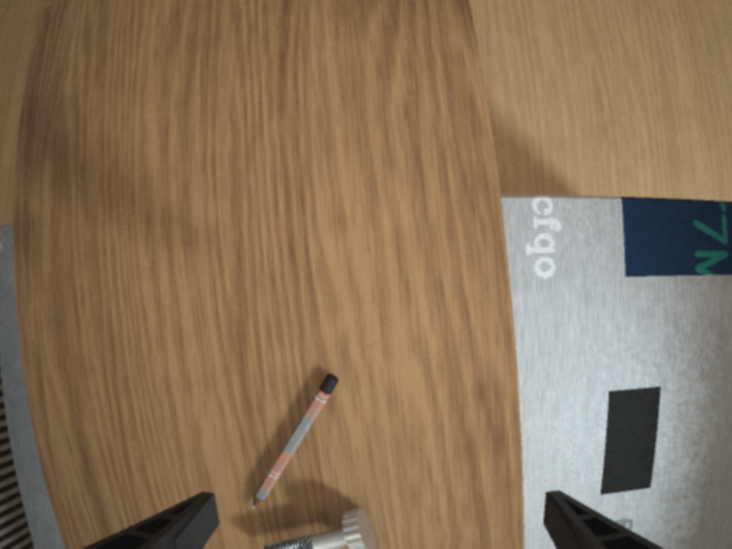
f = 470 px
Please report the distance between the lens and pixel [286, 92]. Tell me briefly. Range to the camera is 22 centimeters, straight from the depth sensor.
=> In camera coordinates, pixel [286, 92] has a depth of 22 centimeters.
